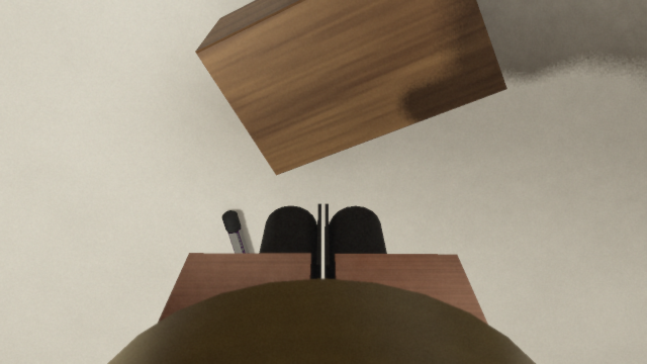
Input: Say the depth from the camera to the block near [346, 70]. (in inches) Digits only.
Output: 7.2
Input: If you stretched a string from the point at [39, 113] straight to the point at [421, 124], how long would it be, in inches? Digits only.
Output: 6.7
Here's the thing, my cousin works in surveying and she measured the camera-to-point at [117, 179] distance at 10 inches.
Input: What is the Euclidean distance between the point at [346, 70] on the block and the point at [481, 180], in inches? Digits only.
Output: 3.6
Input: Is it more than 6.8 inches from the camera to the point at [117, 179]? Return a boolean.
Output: True
